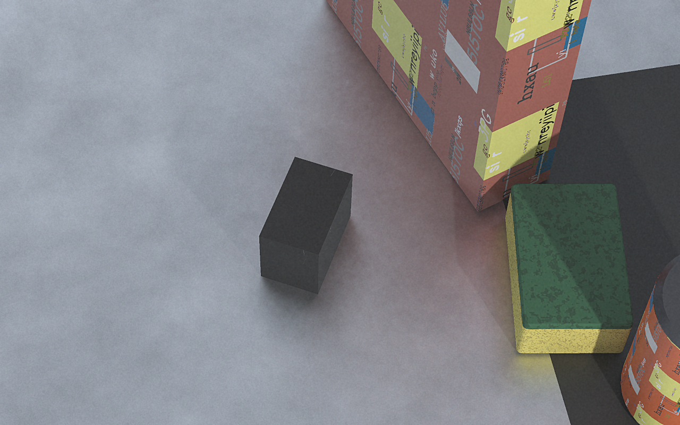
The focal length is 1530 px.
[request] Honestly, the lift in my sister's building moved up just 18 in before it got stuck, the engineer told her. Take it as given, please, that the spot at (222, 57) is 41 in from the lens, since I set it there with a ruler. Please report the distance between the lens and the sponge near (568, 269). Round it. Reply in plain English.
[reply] The camera is 36 in from the sponge near (568, 269).
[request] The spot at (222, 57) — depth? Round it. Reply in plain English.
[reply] That's given as 41 in.
